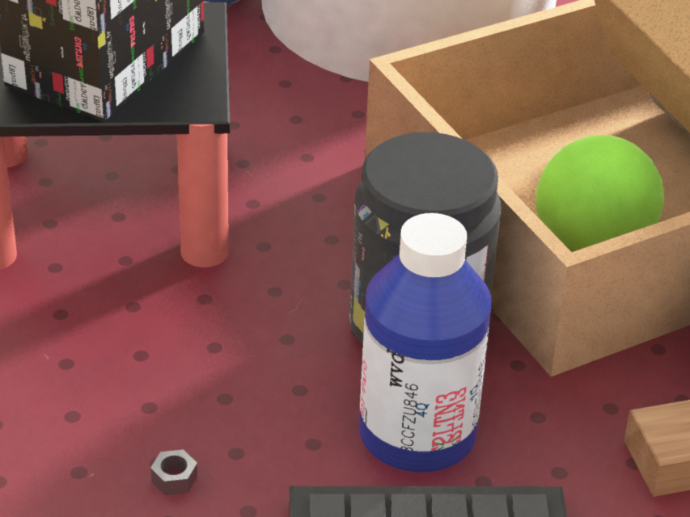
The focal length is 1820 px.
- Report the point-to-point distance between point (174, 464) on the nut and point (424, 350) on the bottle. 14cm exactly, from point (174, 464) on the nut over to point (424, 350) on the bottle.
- 14cm.
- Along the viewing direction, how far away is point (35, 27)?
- 92cm.
